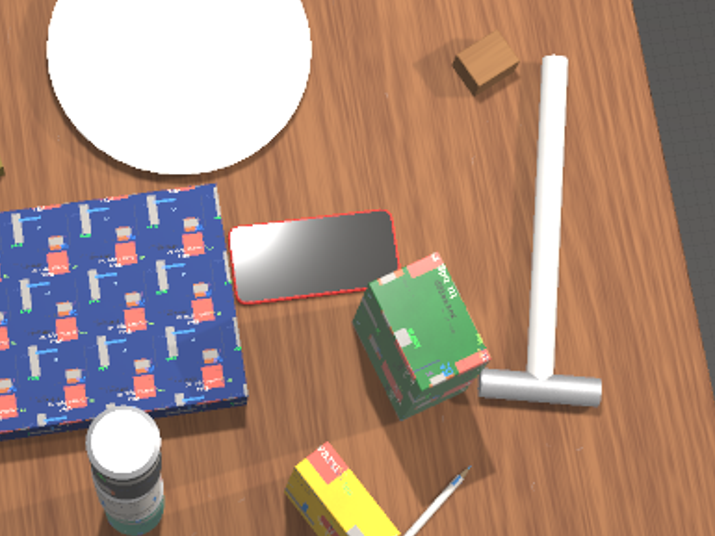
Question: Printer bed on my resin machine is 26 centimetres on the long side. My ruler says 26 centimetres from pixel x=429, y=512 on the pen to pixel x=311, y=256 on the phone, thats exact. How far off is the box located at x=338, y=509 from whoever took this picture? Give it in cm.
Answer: roughly 171 centimetres

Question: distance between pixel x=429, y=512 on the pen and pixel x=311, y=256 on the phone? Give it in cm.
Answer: 26 centimetres

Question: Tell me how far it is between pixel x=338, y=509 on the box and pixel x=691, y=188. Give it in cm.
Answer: roughly 121 centimetres

